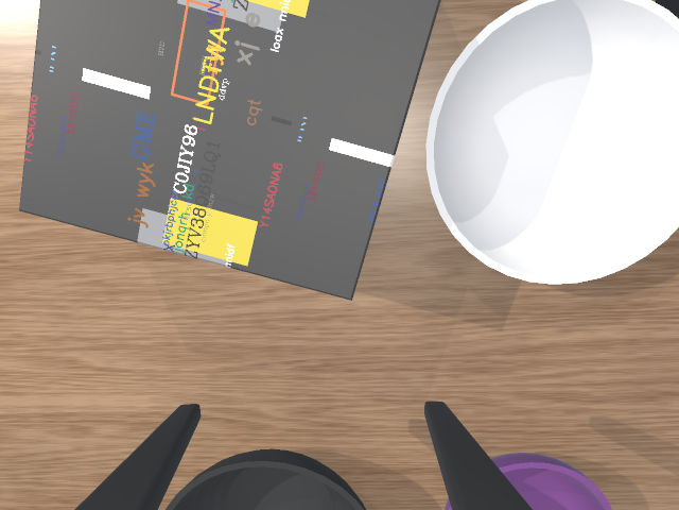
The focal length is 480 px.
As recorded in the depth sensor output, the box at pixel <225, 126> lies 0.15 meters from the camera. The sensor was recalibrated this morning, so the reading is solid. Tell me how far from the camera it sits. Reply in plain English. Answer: Relative to the camera, the box at pixel <225, 126> sits at a depth of 0.15 meters.
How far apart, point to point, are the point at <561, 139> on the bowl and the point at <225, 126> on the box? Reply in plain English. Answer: A straight line from the point at <561, 139> on the bowl to the point at <225, 126> on the box would be 0.141 meters long.
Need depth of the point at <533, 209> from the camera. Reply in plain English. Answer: The point at <533, 209> is at a depth of 0.211 meters.
